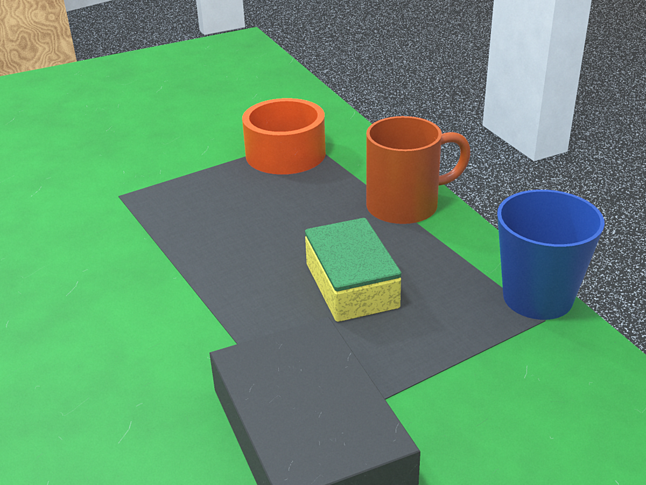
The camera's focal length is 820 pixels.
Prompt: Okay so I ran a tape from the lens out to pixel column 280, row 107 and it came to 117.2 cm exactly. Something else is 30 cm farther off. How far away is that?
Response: That comes to 147.2 cm.

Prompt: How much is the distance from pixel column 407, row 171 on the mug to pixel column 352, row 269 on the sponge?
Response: The direct distance between pixel column 407, row 171 on the mug and pixel column 352, row 269 on the sponge works out to 17.2 cm.

